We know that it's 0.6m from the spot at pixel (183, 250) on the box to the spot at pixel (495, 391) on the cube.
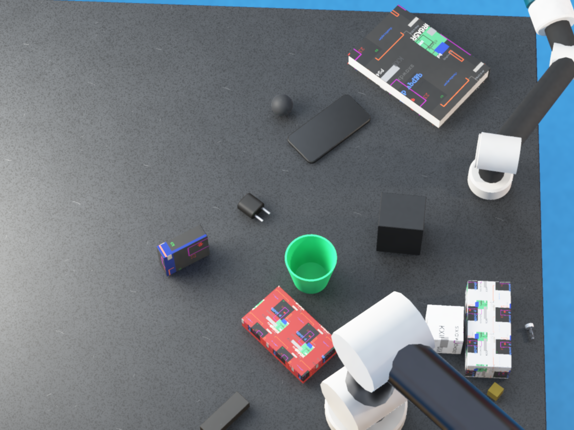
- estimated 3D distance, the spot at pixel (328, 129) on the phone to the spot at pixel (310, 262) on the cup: 0.3m.
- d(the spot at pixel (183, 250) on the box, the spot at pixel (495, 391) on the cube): 0.6m.
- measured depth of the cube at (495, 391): 2.7m.
